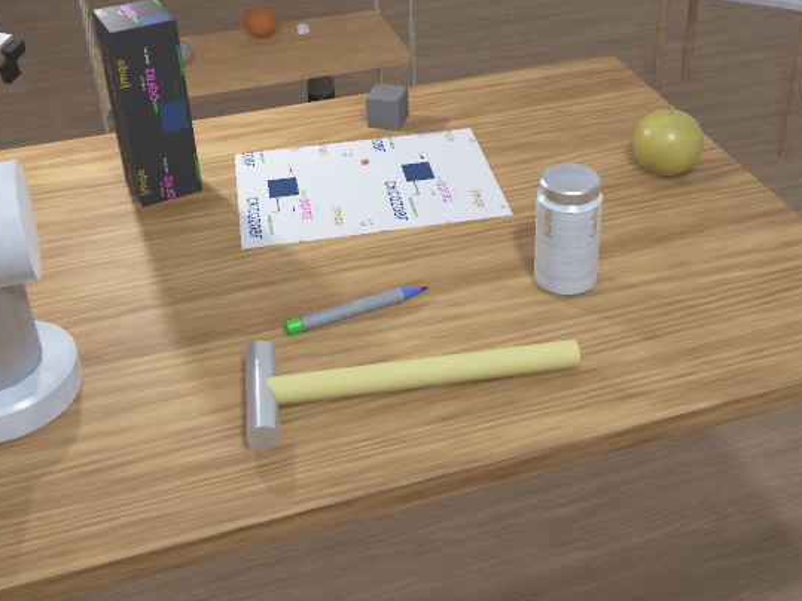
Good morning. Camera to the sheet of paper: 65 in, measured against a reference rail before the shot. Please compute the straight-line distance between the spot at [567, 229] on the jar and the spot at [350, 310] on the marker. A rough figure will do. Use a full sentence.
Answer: The straight-line distance between the spot at [567, 229] on the jar and the spot at [350, 310] on the marker is 12 in.
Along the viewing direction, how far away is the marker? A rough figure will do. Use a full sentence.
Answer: The marker sits 54 in from the camera.
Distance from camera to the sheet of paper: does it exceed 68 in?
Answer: No.
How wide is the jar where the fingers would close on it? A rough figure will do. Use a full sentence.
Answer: The jar has a width of 3 in.
